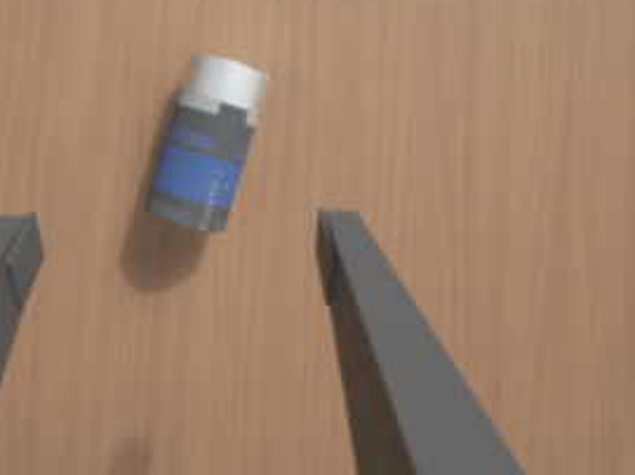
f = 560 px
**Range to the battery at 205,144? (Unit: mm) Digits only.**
157

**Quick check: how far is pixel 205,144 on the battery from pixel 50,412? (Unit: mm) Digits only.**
104

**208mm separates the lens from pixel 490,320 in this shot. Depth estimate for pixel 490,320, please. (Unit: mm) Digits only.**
208

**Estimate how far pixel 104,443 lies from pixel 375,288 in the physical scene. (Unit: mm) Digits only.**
134

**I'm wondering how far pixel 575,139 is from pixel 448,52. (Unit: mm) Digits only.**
53

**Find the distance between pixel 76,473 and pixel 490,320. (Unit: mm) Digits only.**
140

